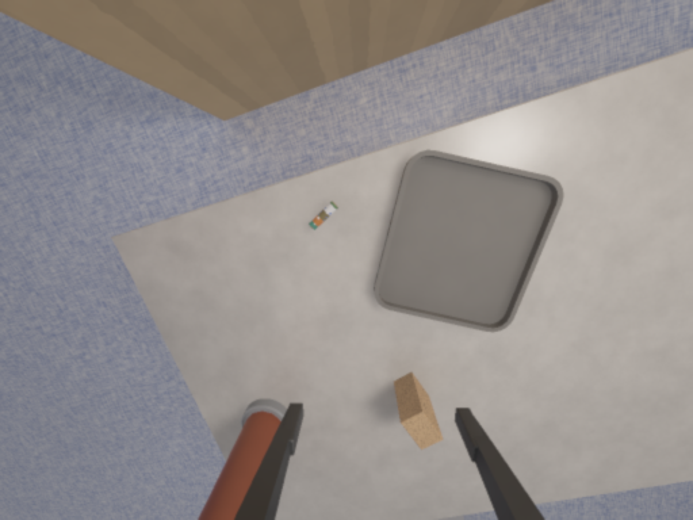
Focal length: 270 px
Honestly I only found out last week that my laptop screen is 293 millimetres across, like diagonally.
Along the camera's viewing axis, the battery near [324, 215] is 408 millimetres out.
